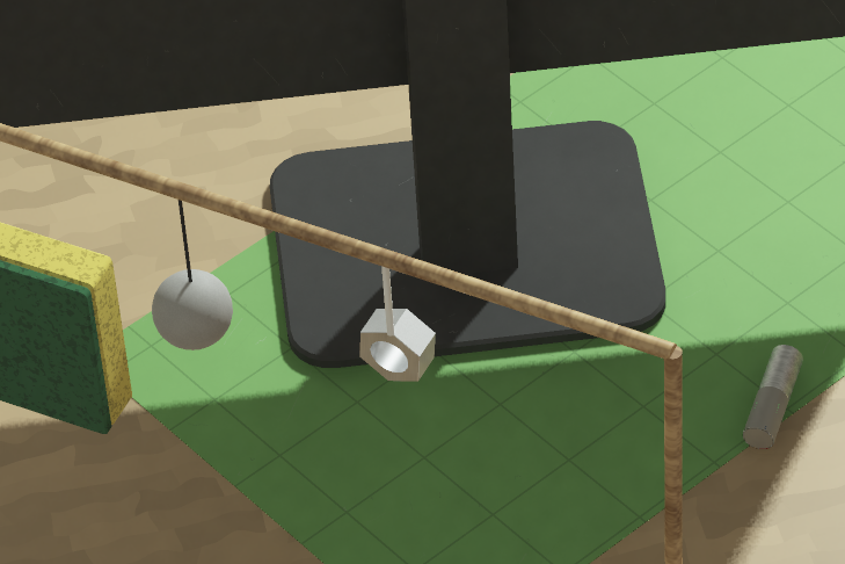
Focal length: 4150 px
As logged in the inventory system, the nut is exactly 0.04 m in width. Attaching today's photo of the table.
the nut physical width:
0.04 m
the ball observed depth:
2.26 m
